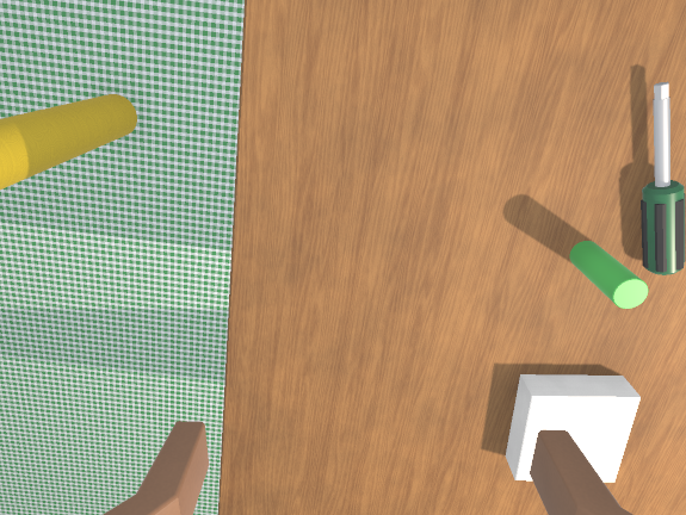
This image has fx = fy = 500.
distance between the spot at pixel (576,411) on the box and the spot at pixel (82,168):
110cm
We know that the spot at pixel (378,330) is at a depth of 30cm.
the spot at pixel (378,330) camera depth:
30cm
